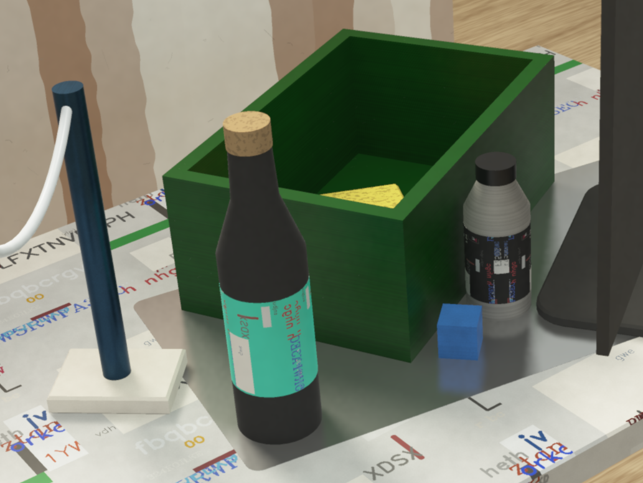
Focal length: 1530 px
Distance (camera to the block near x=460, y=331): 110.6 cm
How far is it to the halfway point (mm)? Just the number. 553
